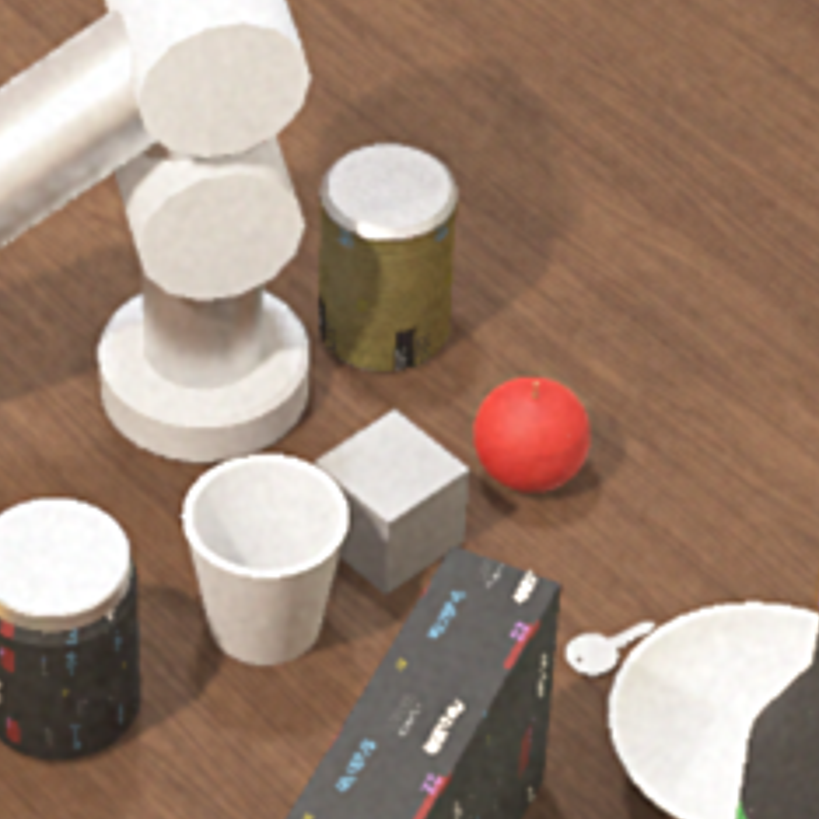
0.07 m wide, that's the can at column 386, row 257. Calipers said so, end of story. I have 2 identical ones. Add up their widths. 0.14 m
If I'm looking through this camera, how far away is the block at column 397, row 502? ~1.97 m
